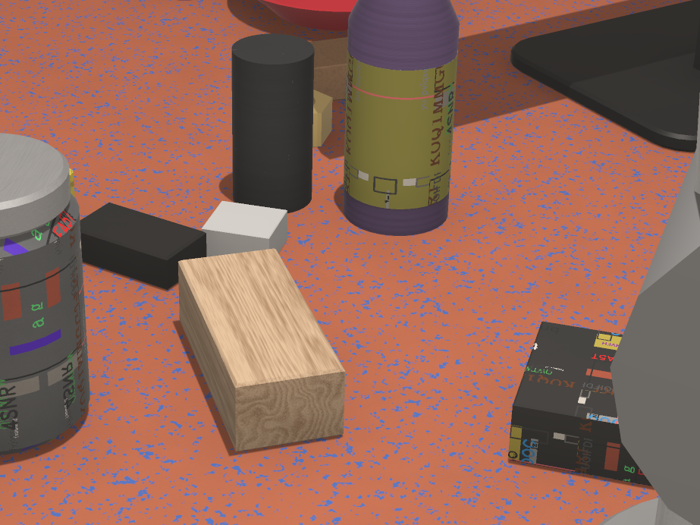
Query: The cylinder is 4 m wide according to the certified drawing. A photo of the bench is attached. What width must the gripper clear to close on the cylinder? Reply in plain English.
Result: Roughly 4 cm. The 4 m figure must have the wrong number or unit.
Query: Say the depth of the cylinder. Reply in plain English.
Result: Roughly 80.8 cm from the viewpoint.
